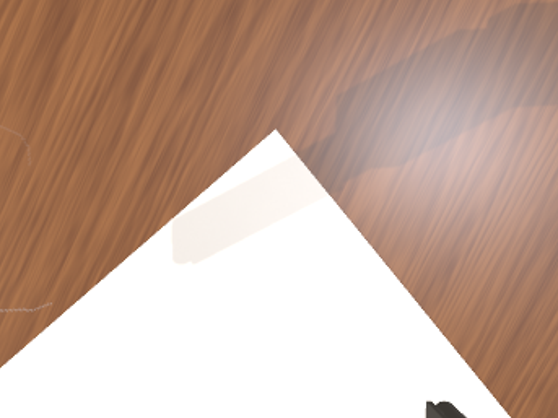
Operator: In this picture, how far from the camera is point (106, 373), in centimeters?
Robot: approx. 17.4 cm
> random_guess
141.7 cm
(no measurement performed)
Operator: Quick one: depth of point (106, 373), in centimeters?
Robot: approx. 17.4 cm
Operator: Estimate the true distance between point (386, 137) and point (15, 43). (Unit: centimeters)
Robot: approx. 11.1 cm
